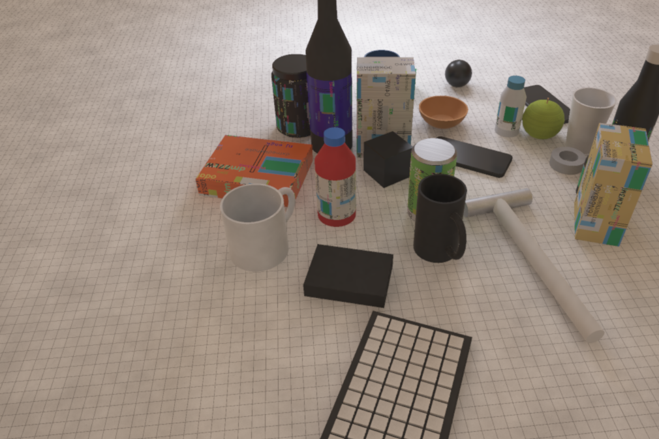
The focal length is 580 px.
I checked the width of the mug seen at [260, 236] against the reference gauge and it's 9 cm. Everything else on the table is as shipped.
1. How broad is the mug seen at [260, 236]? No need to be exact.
9 cm
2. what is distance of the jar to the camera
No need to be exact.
about 105 cm
